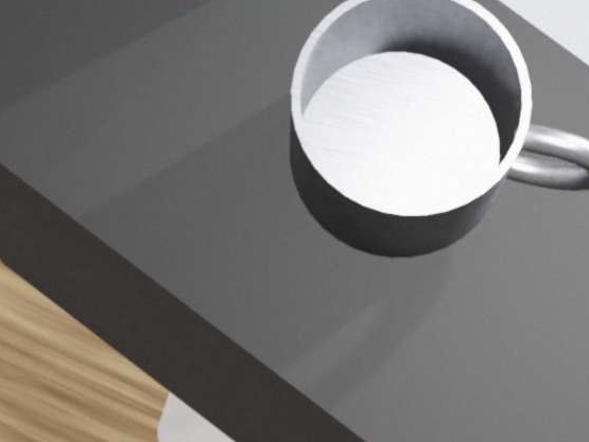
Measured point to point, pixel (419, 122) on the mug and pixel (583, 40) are 13 centimetres apart.
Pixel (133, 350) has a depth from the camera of 115 centimetres.
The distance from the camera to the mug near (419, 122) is 80 centimetres.
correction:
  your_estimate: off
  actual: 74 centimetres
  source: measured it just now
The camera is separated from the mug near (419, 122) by 74 centimetres.
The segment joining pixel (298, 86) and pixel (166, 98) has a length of 9 centimetres.
